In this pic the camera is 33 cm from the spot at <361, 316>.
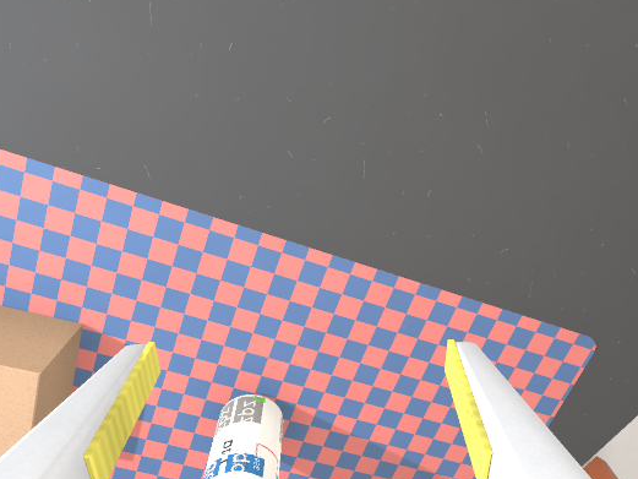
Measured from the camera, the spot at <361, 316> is 33 cm away.
